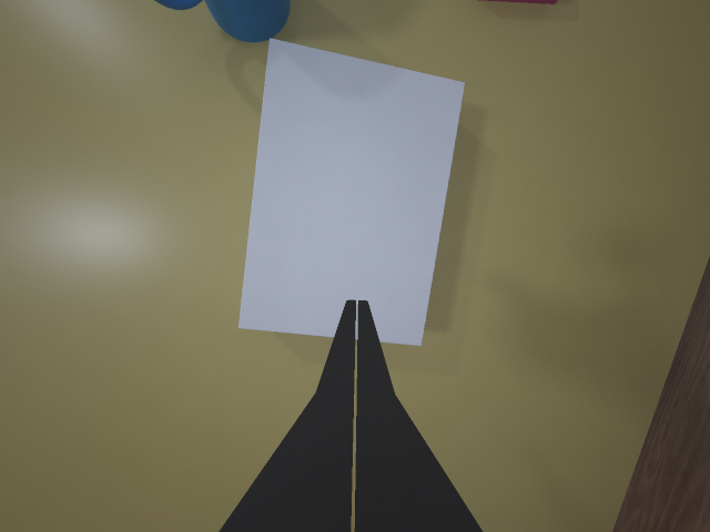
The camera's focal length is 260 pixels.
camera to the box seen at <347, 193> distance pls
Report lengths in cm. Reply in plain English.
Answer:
It's about 20.6cm away.
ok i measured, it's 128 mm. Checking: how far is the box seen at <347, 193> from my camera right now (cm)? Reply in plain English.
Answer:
It's 12.8cm away.
